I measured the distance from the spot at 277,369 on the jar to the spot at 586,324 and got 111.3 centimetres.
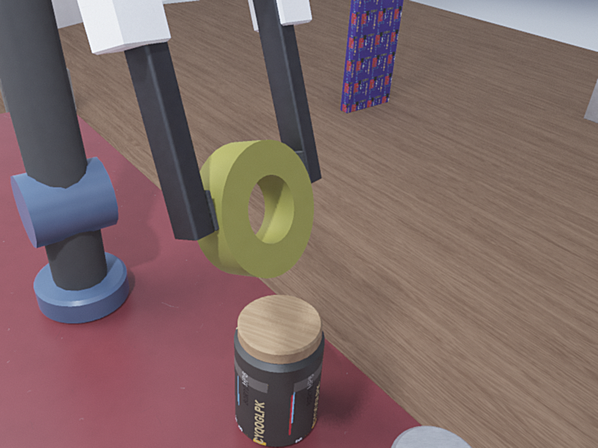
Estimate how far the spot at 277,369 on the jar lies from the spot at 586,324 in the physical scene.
111.3 centimetres
